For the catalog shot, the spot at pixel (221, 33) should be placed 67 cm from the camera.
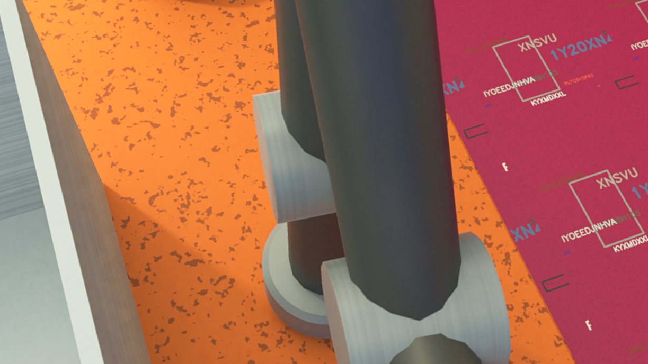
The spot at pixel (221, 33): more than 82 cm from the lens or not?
No.
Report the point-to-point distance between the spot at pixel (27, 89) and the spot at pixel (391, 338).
18.2 cm.
